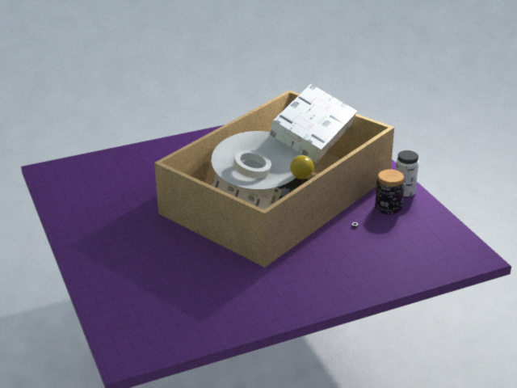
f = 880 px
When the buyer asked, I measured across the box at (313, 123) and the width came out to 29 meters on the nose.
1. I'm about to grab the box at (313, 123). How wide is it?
29 meters can't be right. It looks like about 0.18 meters.
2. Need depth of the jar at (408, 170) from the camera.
Approximately 2.54 meters
